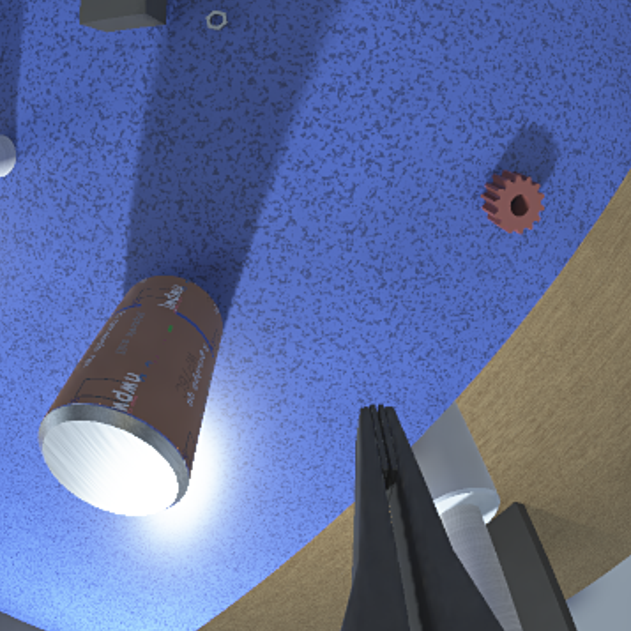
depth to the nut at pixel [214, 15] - 164 millimetres
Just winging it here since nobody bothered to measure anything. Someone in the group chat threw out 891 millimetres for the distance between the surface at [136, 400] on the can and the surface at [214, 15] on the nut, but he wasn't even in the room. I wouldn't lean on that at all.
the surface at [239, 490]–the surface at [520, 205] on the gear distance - 303 millimetres
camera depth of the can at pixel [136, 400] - 140 millimetres
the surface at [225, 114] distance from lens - 193 millimetres
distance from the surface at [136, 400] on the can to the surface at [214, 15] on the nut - 181 millimetres
